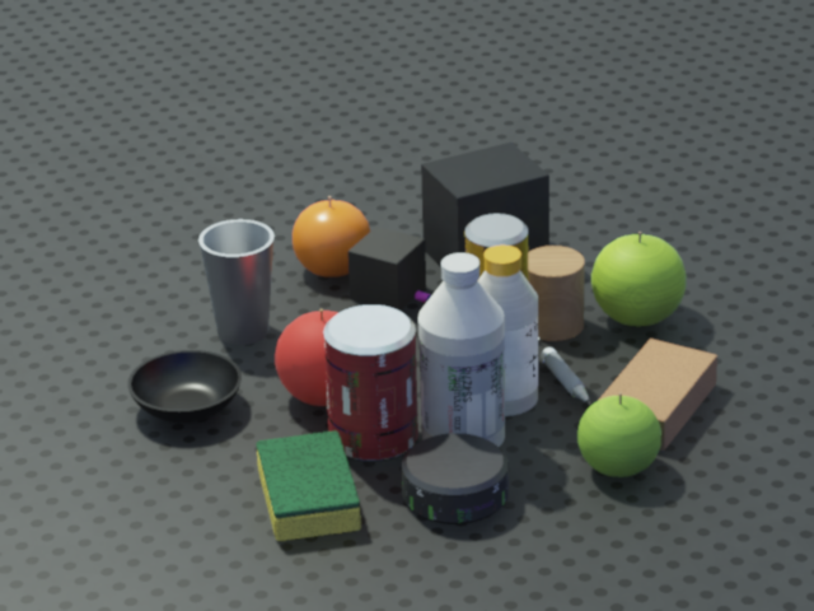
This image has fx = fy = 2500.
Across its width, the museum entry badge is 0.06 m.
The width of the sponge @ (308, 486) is 0.07 m.
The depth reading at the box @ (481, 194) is 2.25 m.
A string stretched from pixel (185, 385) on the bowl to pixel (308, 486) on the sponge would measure 0.22 m.
